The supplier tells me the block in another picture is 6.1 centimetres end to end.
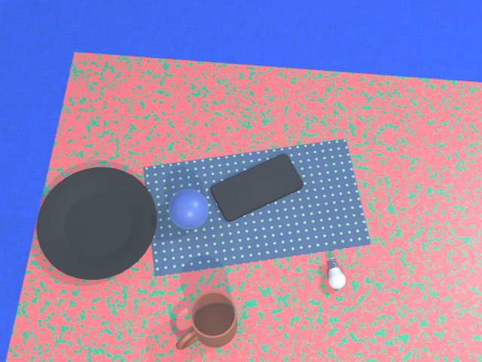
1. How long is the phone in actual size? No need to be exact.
It's 15 centimetres long.
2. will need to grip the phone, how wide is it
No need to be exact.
7 centimetres
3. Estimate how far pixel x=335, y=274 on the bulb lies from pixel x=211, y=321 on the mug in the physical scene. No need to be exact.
About 21 centimetres apart.
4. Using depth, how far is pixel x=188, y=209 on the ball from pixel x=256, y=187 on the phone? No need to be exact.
They're about 14 centimetres apart.
